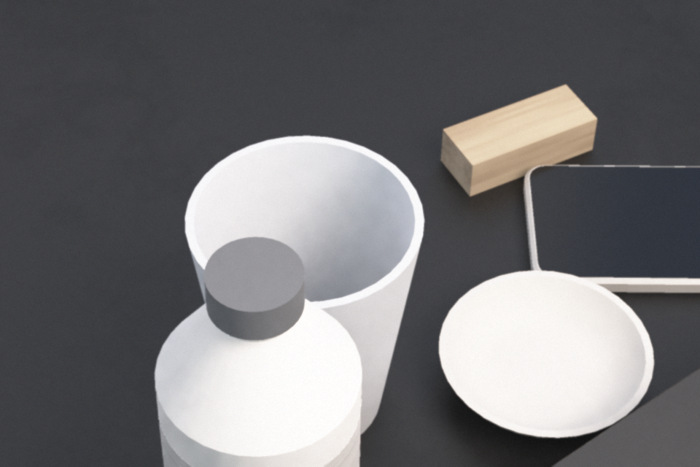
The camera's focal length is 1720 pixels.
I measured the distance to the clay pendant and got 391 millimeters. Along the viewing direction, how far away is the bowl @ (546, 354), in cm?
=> 68.4
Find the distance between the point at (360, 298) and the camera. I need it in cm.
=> 57.7
